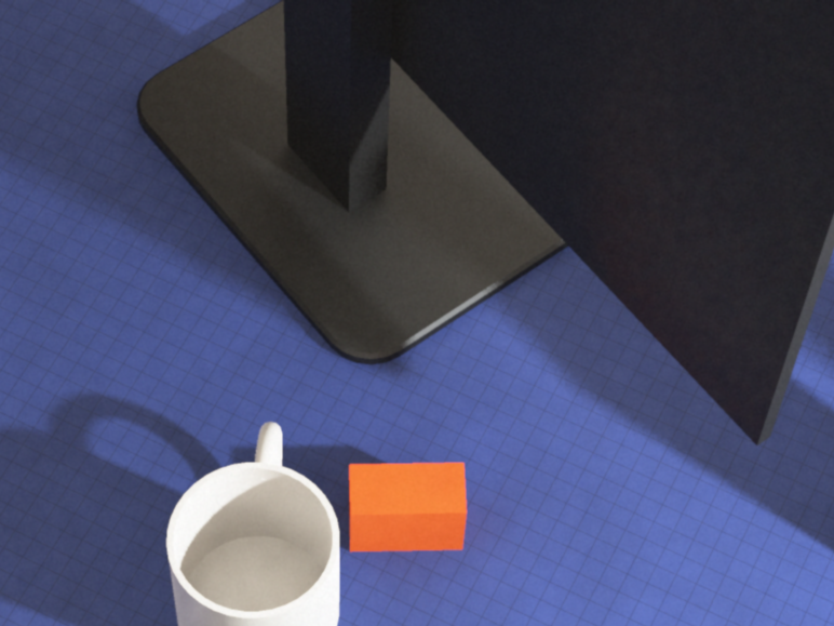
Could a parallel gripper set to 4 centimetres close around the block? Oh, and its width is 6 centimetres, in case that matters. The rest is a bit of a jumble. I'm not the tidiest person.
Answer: no
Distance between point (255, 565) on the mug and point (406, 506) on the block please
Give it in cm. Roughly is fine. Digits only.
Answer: 9
